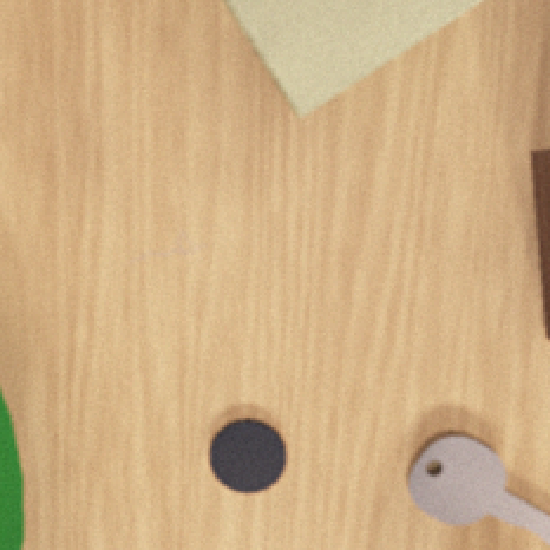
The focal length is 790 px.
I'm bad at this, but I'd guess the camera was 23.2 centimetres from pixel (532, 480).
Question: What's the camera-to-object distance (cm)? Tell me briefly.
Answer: In camera coordinates, pixel (532, 480) has a depth of 19.5 centimetres.

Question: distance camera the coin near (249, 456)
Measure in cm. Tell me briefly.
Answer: The camera sees the coin near (249, 456) at a depth of 18.9 centimetres.

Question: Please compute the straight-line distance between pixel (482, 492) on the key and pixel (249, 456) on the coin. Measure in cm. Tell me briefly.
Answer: Straight-line distance, pixel (482, 492) on the key to pixel (249, 456) on the coin: 5.5 centimetres.

